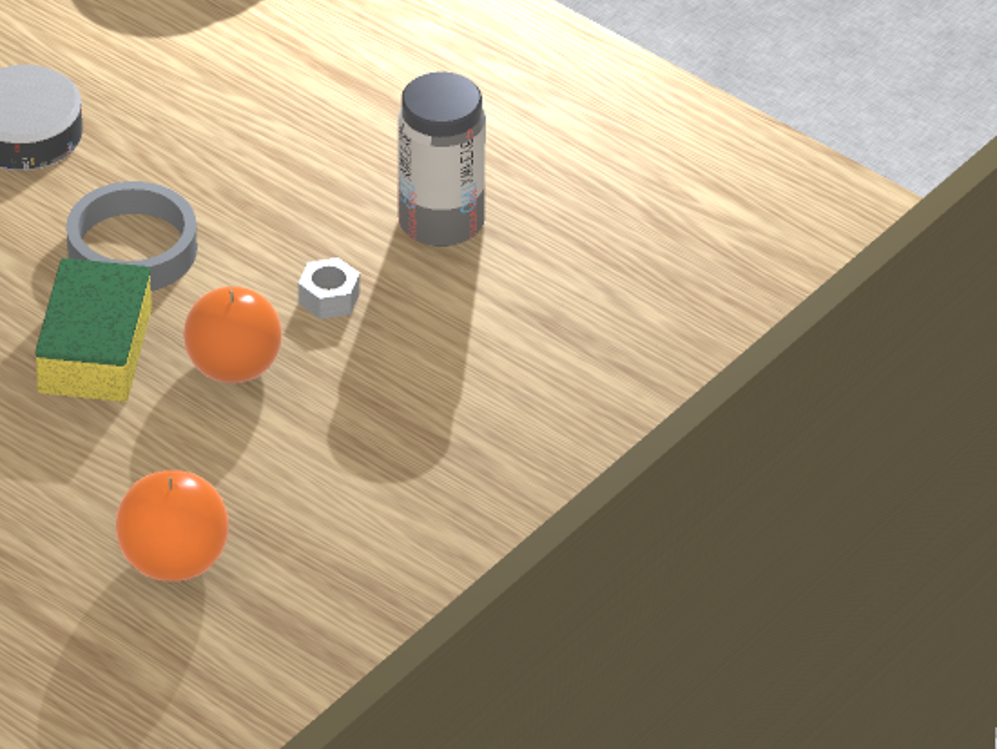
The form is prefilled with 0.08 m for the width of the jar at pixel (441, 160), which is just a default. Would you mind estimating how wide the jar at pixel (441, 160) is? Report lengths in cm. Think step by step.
Depth ≈ 468.9 cm
Opposite edges: (399, 159), (484, 159)
Span in pixels = 484 - 399 = 85 px
Focal length ≈ 6650 px
Real span = depth × span in pixels / focal length = 468.9 × 85 / 6650 = 6.0 cm
